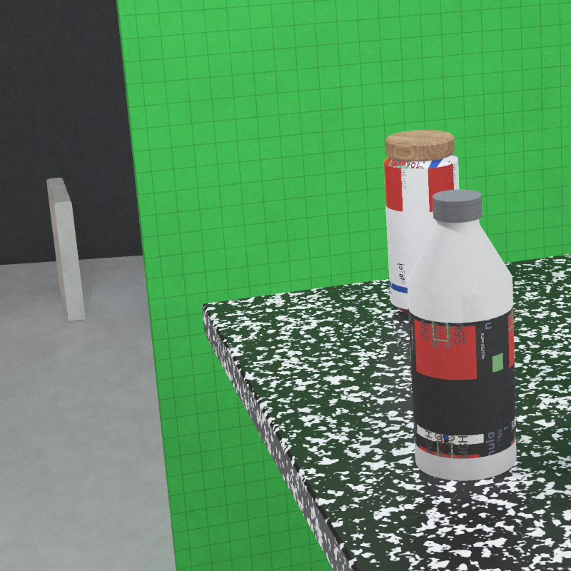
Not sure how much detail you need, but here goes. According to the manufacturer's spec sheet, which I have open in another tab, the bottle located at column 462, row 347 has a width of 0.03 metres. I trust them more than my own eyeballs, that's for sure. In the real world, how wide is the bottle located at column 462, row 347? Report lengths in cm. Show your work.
True size ~ 3.0 cm (as stated)
There's nothing to calculate: the width is 3.0 cm.
